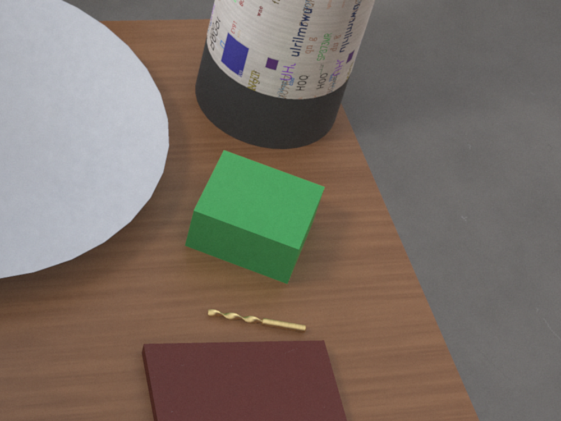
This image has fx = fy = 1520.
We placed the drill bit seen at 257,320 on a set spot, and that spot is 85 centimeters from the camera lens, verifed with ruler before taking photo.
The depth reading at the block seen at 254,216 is 87 centimeters.
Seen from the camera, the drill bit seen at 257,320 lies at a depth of 85 centimeters.
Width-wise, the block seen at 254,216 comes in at 6 centimeters.
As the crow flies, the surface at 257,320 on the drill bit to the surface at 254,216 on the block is 6 centimeters.
